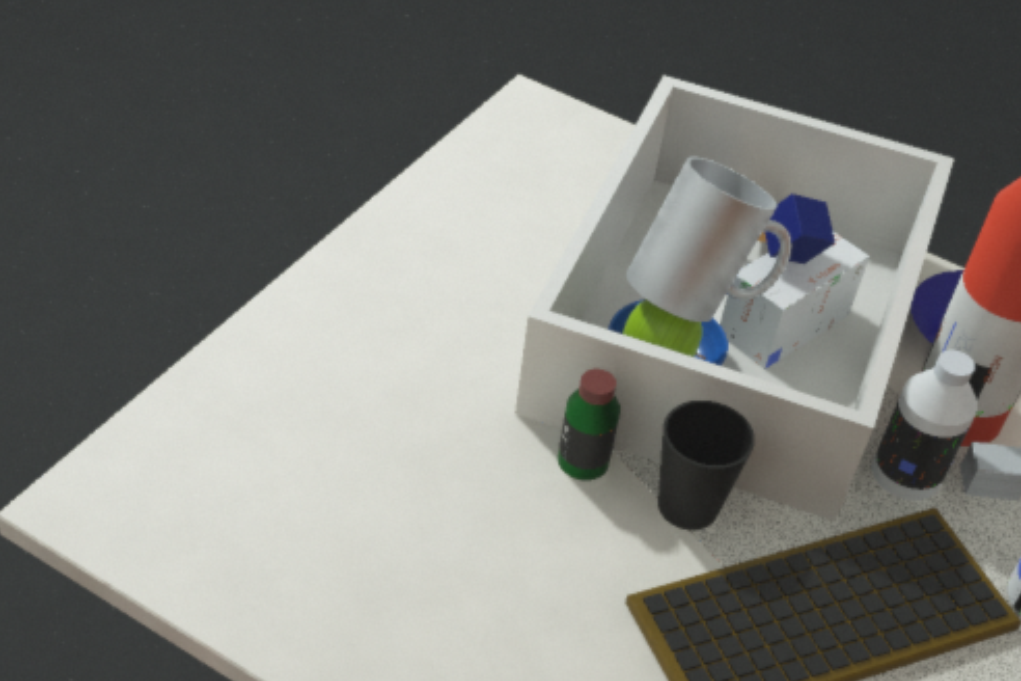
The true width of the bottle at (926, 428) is 6.2 centimeters.
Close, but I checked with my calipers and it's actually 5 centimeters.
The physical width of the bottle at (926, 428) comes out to 5 centimeters.
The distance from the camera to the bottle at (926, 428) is 99 centimeters.
